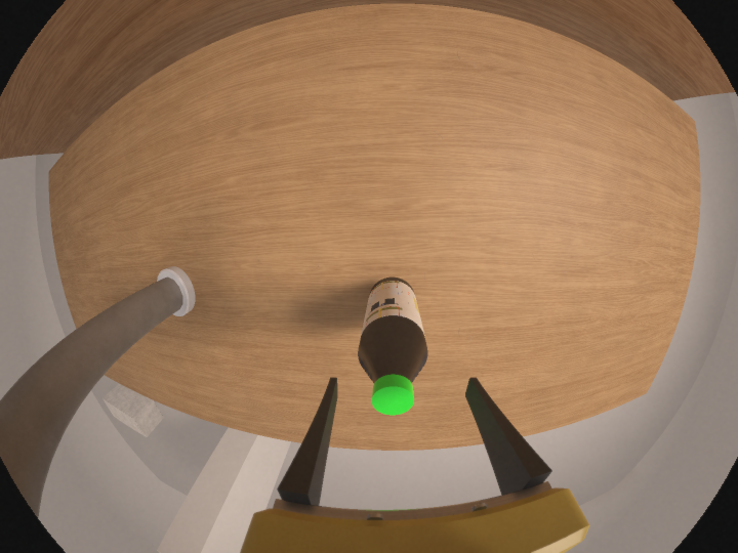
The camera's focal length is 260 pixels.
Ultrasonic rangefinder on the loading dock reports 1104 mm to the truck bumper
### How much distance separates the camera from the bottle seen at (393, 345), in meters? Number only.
0.195

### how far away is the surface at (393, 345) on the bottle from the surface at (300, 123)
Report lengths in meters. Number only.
0.287

